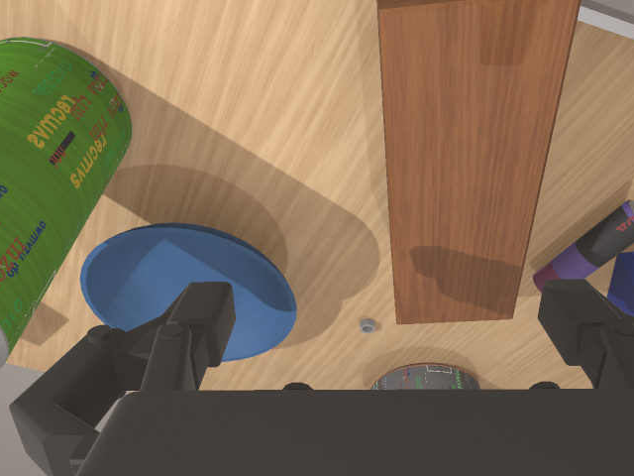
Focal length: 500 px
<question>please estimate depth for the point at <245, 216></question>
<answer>268 millimeters</answer>
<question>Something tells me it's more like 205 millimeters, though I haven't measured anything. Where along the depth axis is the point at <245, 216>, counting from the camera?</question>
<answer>268 millimeters</answer>
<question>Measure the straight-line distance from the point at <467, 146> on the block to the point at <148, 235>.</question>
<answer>179 millimeters</answer>
